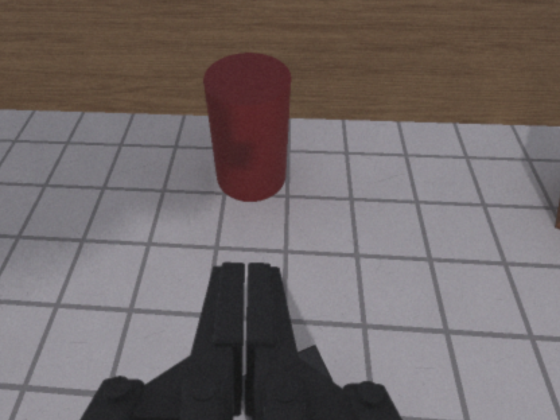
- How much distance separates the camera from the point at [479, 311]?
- 25.4 cm or so.
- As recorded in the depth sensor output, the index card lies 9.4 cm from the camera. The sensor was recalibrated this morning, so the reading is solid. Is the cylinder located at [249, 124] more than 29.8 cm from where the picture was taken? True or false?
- false
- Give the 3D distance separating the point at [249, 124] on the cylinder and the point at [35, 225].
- Looks like 16.7 cm.
